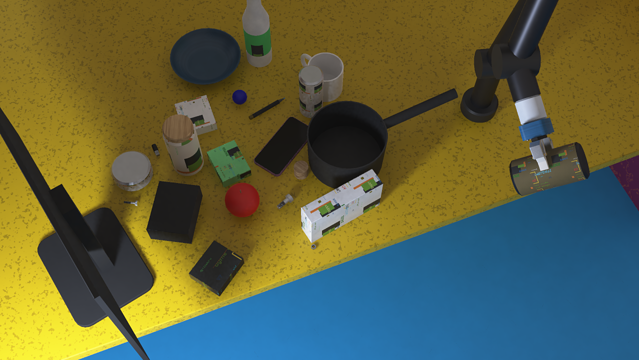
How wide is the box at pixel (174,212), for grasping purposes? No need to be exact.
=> 0.1 metres
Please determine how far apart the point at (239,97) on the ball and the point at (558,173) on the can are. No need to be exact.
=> 0.7 metres
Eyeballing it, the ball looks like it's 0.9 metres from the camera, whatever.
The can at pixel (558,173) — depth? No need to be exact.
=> 1.2 metres
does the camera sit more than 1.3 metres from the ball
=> Yes
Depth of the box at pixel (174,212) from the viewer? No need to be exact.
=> 1.5 metres
